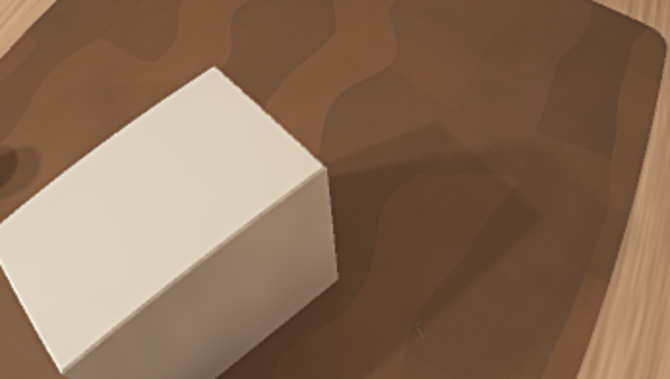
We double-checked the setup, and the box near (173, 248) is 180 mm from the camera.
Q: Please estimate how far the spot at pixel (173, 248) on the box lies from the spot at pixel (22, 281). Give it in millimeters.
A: 57 mm
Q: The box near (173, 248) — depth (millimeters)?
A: Using the given value, 180 mm.
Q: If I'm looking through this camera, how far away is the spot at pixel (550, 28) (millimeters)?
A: 367 mm.
